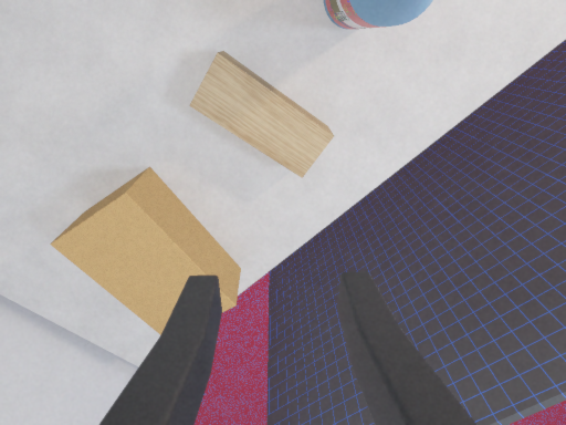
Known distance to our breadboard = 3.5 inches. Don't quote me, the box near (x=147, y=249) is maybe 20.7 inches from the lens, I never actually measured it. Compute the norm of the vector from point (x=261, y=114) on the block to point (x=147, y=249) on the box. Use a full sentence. Measured in 3D, the distance from point (x=261, y=114) on the block to point (x=147, y=249) on the box is 8 inches.
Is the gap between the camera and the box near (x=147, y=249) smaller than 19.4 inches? Yes
